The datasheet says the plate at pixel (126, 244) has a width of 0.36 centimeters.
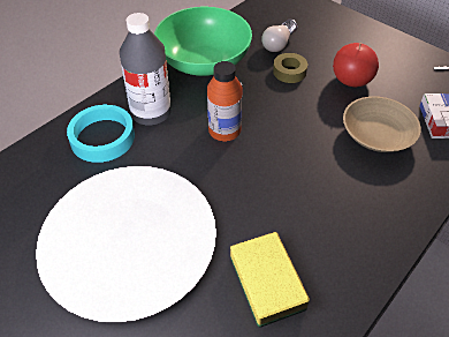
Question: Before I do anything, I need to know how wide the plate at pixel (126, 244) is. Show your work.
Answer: 0.36 centimeters can't be right, so I'll go by the picture.
Depth: about 62.5 cm
Endpoints: (44, 285), (207, 203)
Size in the image = sqrt((207 - 44)^2 + (285 - 203)^2) = 182 px
Focal length: about 510 px
Real size = depth * size in the image / focal length = 62.5 * 182 / 510 = 22.3 cm
